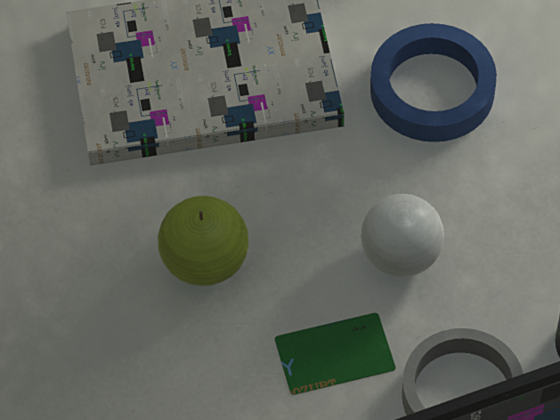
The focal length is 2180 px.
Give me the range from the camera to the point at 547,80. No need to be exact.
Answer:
about 186 centimetres
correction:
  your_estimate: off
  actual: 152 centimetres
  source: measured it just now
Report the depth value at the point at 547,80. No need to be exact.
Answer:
152 centimetres
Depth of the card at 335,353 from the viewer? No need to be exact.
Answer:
about 141 centimetres
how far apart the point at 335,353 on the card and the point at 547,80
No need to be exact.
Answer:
about 26 centimetres
